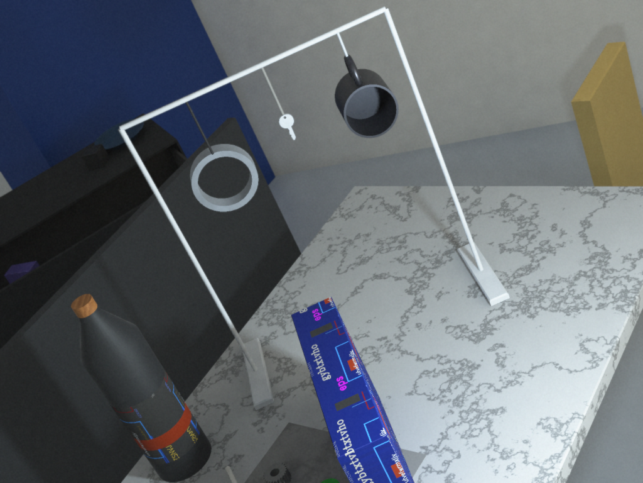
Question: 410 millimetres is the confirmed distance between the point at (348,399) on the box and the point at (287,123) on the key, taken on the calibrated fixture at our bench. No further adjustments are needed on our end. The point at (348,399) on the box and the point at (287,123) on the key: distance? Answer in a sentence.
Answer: The segment joining the point at (348,399) on the box and the point at (287,123) on the key has a length of 410 millimetres.

